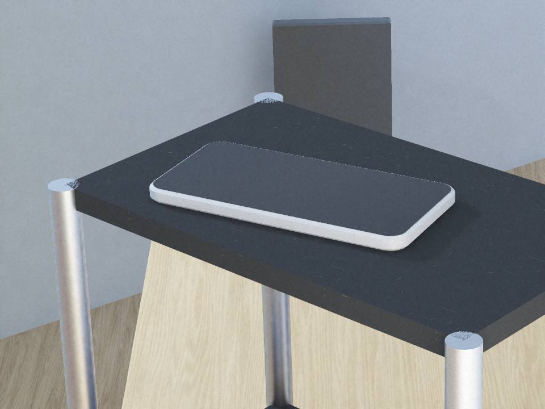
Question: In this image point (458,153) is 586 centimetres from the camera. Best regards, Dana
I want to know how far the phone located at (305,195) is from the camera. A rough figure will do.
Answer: That's 139 centimetres.

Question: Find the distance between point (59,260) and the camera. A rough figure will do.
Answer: The camera is 147 centimetres from point (59,260).

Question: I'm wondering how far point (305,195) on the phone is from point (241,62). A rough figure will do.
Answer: I get 390 centimetres.

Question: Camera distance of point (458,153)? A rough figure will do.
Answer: You said it's 586 centimetres.

